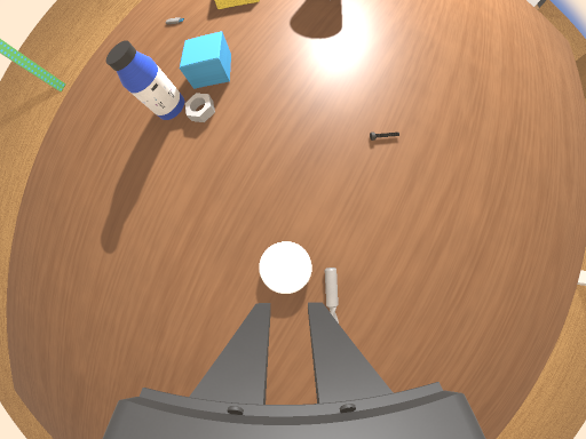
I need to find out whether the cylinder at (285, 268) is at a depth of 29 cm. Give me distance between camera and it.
About 23.4 cm
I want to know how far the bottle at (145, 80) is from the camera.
About 19.3 cm
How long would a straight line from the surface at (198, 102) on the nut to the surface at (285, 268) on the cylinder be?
About 22.5 cm
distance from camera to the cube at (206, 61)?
About 22.6 cm
